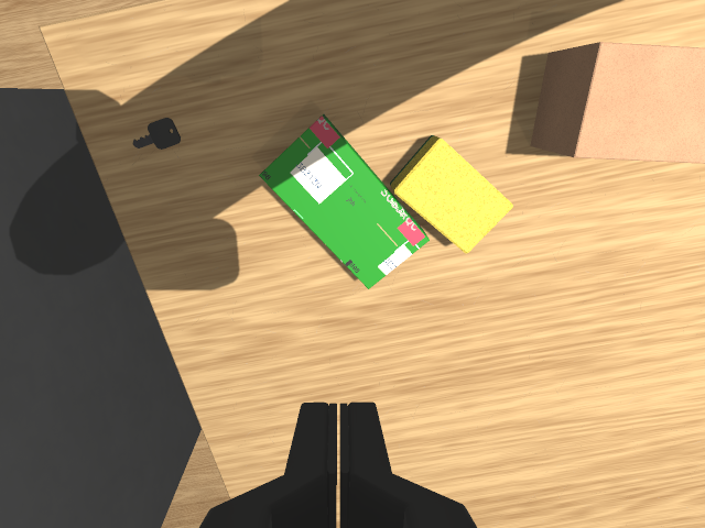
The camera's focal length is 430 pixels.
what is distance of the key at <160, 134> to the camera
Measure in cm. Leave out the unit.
39

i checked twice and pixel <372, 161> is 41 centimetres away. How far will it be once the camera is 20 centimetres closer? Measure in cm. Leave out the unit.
21

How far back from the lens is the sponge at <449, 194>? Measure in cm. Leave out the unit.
39

